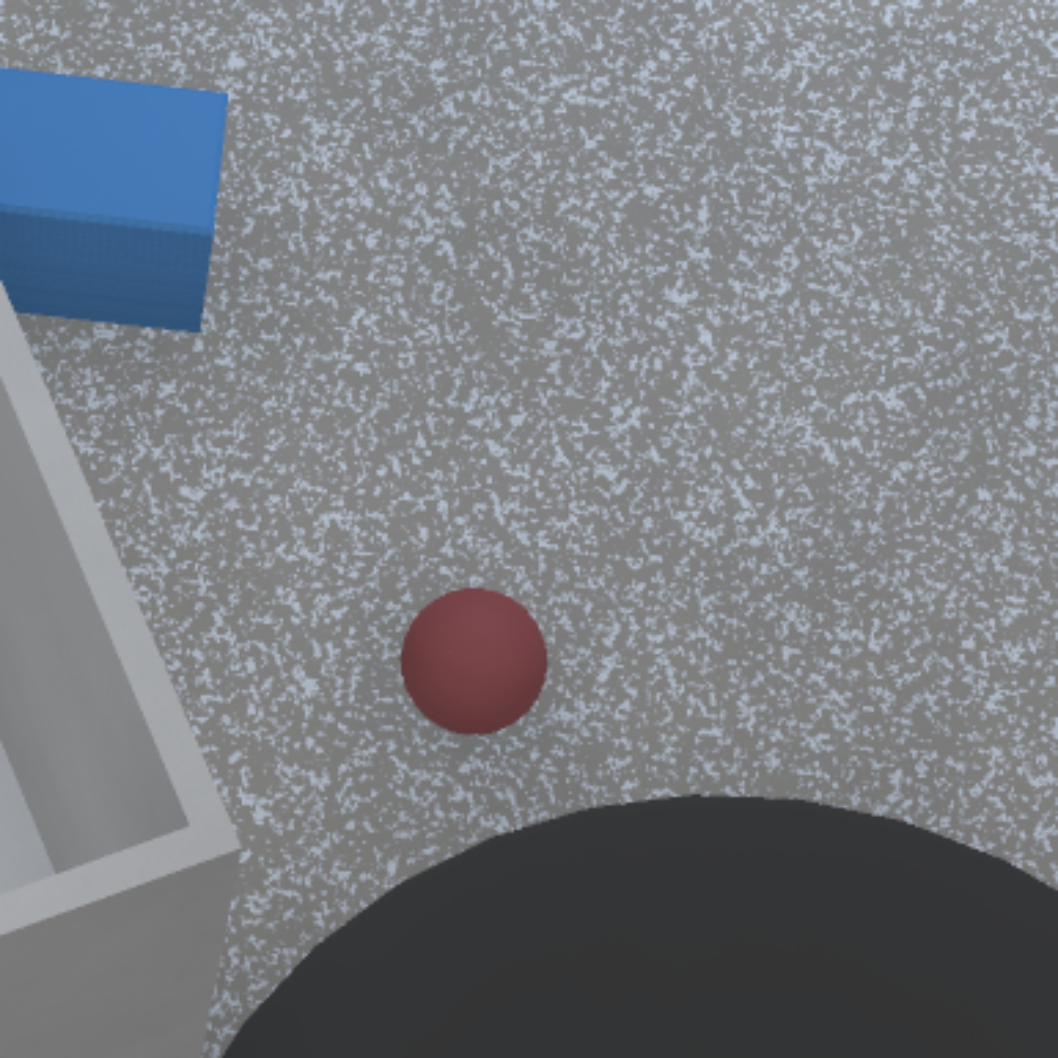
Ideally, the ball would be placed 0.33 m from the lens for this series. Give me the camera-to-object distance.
1.24 m.
